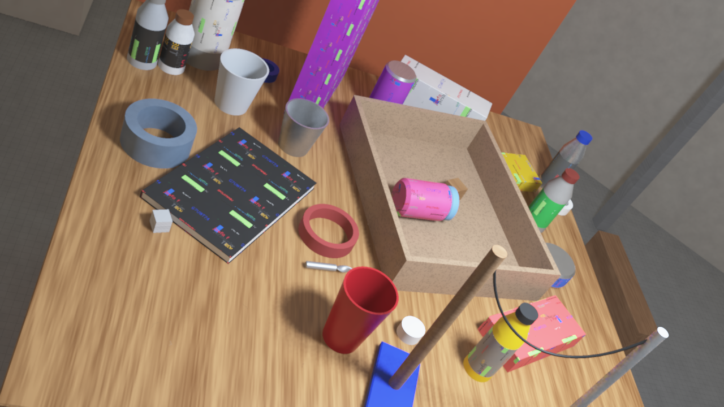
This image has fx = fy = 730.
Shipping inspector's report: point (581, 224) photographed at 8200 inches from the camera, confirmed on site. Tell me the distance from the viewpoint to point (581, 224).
That 8200 inches doesn't fit this picture. I'd estimate 129.1 inches.

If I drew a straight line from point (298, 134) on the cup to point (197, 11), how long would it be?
approx. 11.5 inches

